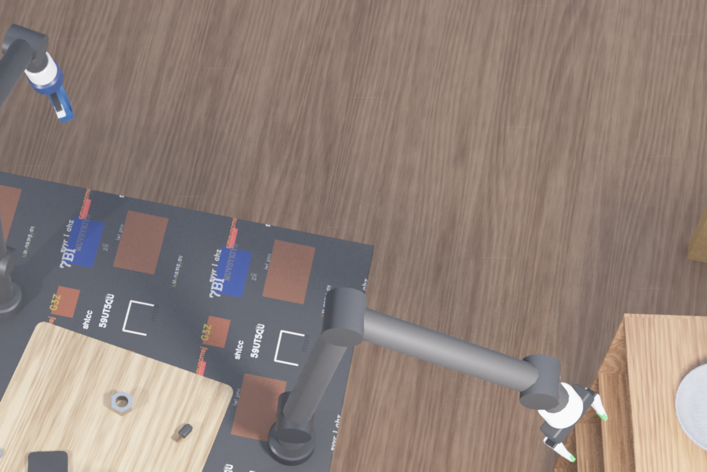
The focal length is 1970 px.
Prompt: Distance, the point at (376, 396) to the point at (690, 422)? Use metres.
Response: 1.24 m

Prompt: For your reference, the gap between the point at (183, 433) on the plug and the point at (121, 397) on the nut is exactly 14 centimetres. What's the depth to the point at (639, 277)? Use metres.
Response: 4.93 m

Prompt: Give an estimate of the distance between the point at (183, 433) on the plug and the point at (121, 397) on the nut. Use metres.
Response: 0.14 m

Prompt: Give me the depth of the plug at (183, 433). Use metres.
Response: 3.74 m

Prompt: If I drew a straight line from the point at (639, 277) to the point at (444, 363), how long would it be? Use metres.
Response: 1.69 m

